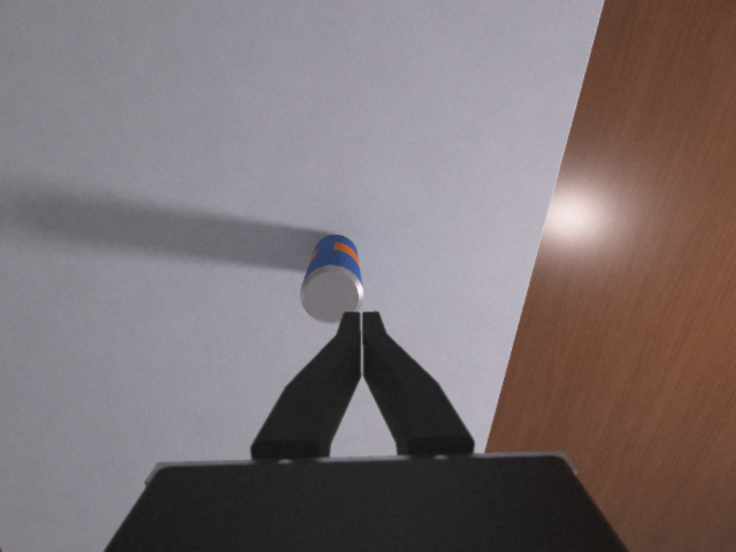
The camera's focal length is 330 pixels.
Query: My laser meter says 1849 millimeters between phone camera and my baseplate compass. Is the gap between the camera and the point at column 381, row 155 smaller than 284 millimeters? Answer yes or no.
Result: no
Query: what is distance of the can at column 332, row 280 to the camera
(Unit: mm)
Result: 268 millimeters
